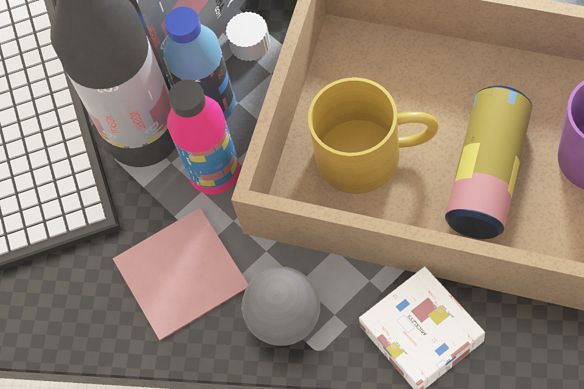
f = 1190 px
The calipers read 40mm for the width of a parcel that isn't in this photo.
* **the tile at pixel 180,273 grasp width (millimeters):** 93
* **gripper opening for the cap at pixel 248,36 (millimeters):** 40
